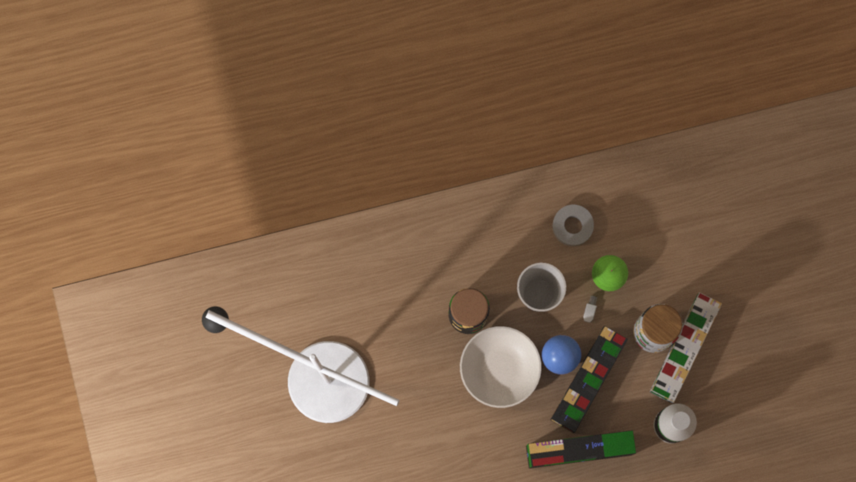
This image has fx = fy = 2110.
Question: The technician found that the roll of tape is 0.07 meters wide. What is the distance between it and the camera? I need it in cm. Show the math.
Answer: Physical span = 7.0 cm (given)
Endpoints: (553, 225), (593, 225)
Apparent span = 593 - 553 = 40 px
Depth = focal length * physical span / apparent span = 2110 * 7.0 / 40 = 369.2 cm
